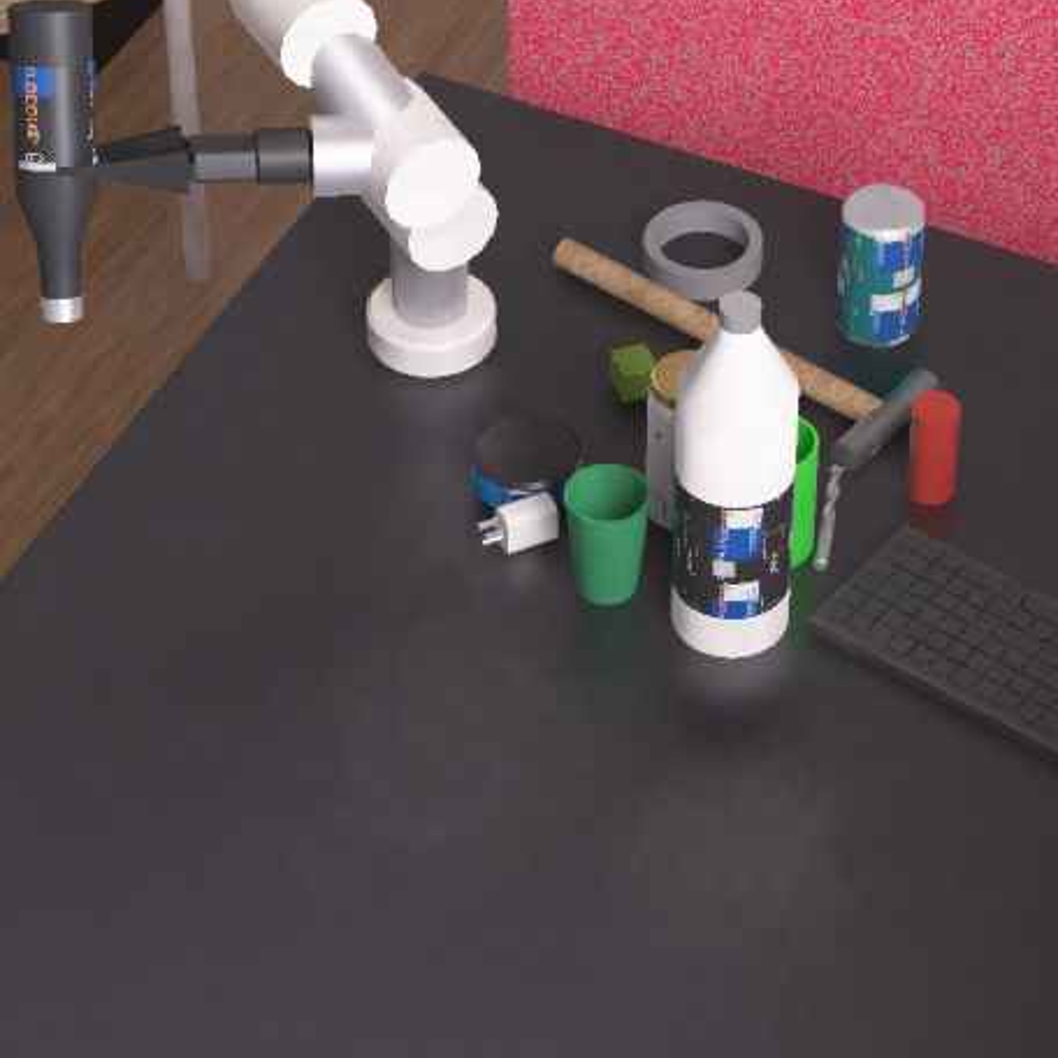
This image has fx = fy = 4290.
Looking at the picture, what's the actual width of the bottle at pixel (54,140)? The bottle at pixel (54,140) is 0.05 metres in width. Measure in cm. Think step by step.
Actual span ≈ 5.0 cm, as given
No estimate is needed, so the answer is 5.0 cm.
